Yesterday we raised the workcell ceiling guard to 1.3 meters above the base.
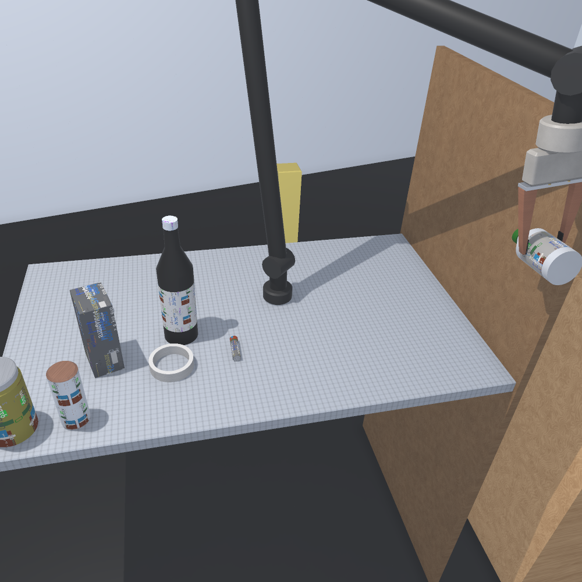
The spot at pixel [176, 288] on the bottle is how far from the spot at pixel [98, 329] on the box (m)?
0.173 meters or so.
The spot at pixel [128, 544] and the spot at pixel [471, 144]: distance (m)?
Straight line: 1.61 meters.
